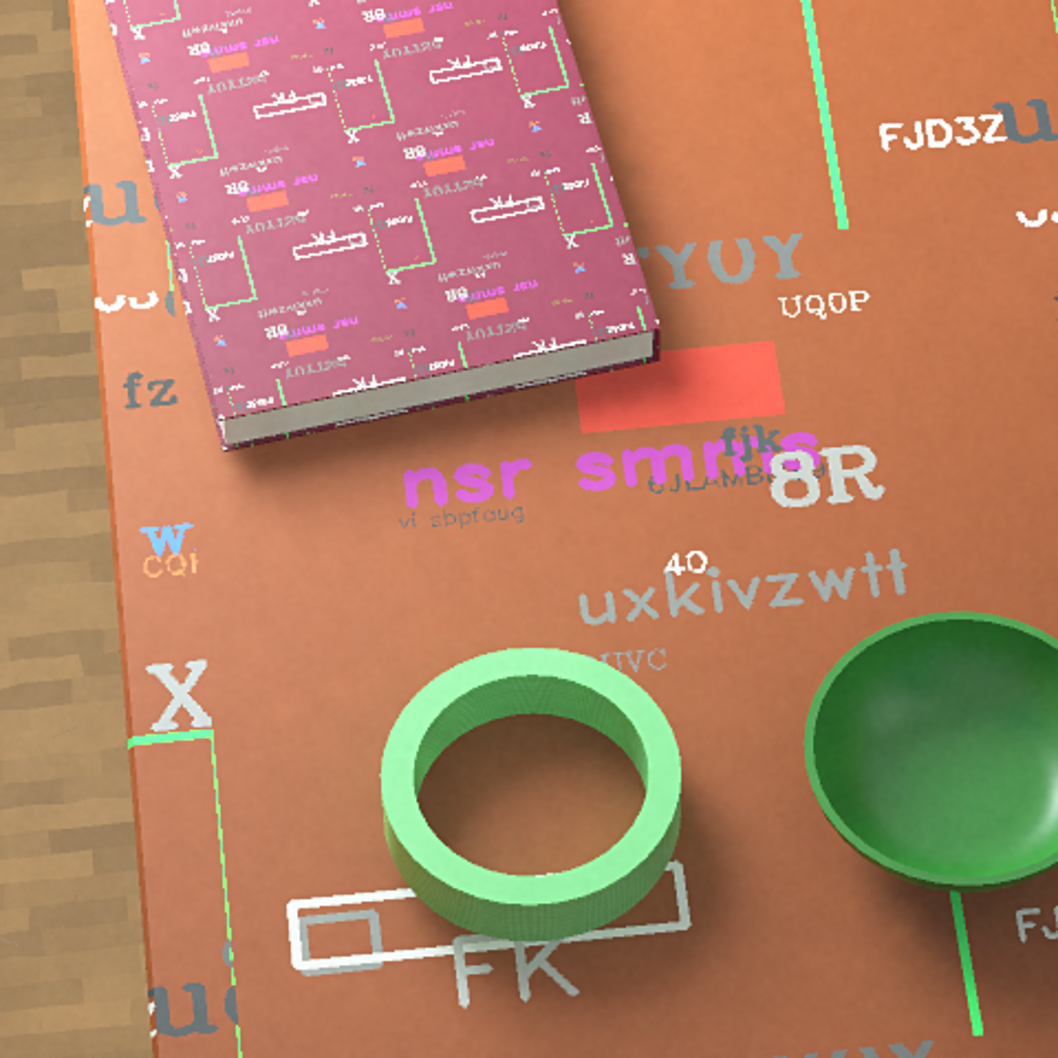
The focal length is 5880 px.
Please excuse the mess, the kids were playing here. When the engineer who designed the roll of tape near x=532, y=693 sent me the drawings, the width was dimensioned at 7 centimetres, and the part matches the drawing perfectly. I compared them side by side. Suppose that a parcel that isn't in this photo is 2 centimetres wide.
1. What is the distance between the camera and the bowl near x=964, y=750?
~142 centimetres
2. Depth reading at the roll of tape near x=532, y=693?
~141 centimetres
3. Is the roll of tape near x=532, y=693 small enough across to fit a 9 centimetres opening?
Yes
